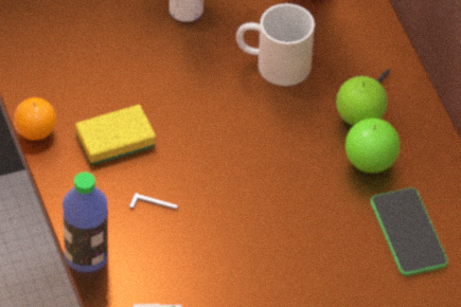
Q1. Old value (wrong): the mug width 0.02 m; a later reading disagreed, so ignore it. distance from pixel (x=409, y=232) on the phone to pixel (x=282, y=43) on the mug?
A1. 0.36 m

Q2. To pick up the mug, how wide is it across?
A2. 0.1 m

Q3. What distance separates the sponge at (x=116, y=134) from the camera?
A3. 4.31 m

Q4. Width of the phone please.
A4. 0.07 m

